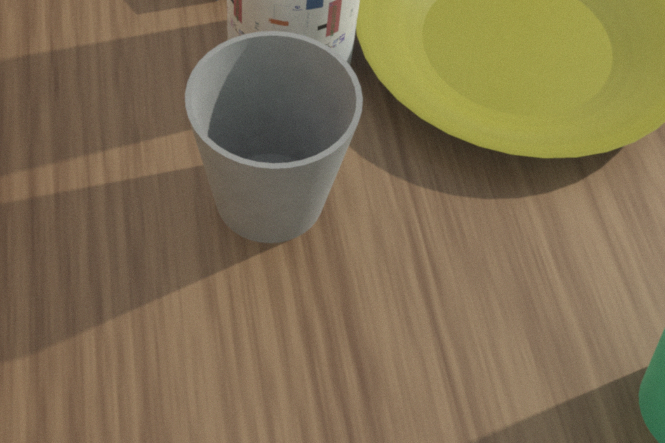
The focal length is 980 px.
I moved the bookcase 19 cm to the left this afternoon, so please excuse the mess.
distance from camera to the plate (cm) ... 60.7
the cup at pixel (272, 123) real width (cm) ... 8
